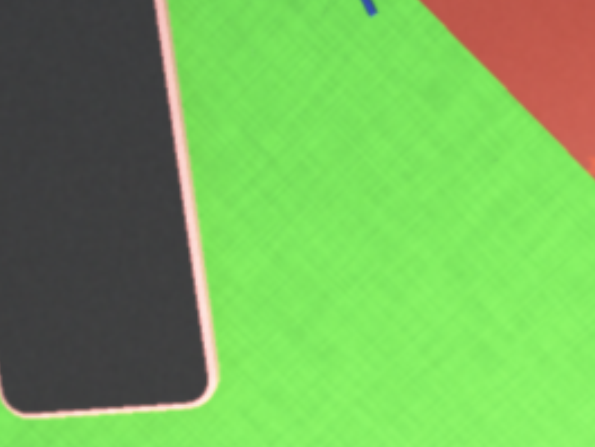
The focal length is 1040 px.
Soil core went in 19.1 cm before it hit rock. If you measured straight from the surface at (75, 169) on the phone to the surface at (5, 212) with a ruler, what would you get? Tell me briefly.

It comes to 2.8 cm.

